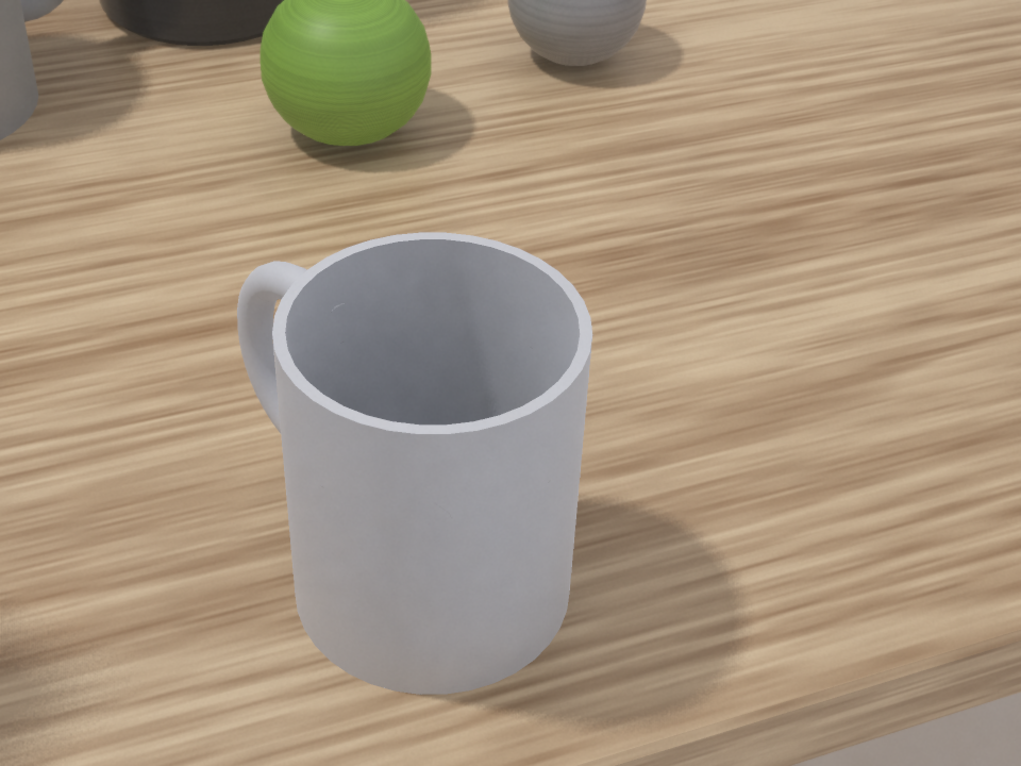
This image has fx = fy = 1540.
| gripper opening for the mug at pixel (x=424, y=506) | 74 mm |
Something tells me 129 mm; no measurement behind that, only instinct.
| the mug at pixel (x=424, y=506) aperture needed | 74 mm |
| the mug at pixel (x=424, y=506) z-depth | 349 mm |
